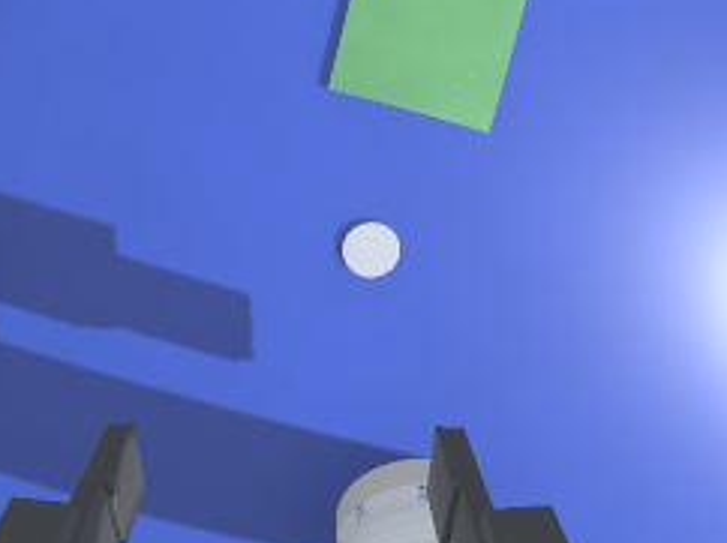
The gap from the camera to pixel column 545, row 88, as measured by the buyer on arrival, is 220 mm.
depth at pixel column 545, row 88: 220 mm
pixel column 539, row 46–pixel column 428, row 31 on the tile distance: 43 mm
